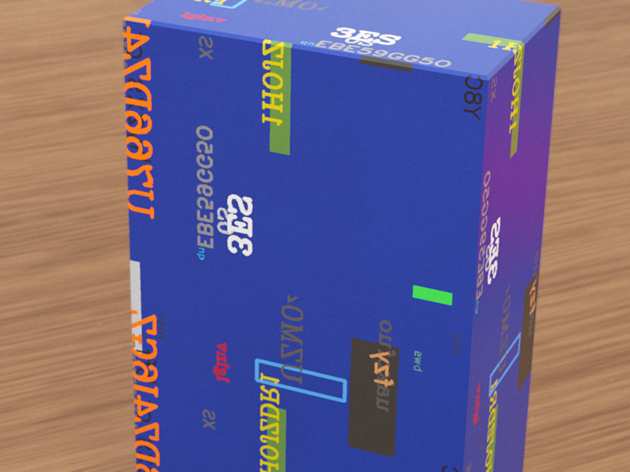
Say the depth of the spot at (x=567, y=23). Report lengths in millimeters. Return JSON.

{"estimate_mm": 943}

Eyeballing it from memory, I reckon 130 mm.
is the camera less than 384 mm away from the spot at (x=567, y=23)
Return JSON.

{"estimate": false}

